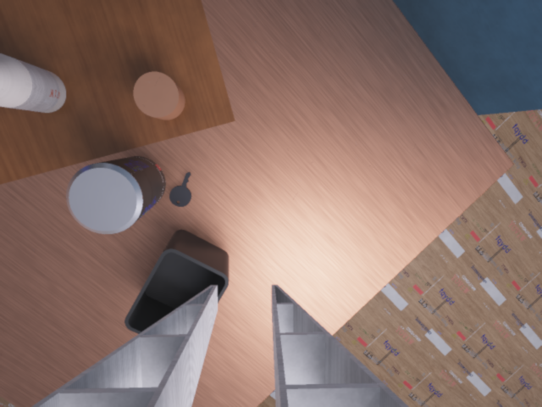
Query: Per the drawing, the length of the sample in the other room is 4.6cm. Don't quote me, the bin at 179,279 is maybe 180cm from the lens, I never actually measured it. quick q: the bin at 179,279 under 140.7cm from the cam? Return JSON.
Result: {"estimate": true}
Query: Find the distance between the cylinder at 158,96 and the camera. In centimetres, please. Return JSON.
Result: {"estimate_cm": 35.3}
